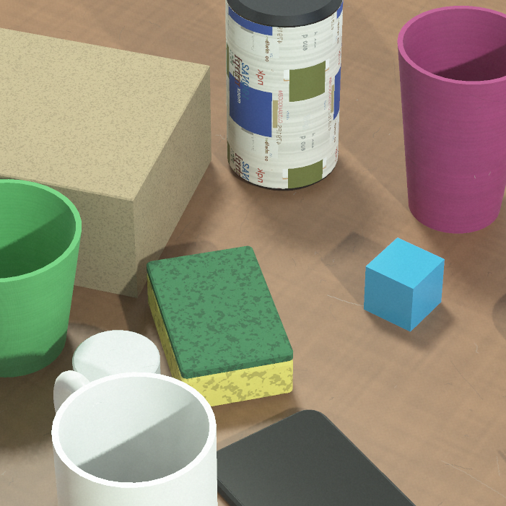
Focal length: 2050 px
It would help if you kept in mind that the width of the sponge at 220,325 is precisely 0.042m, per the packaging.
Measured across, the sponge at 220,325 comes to 0.042m.
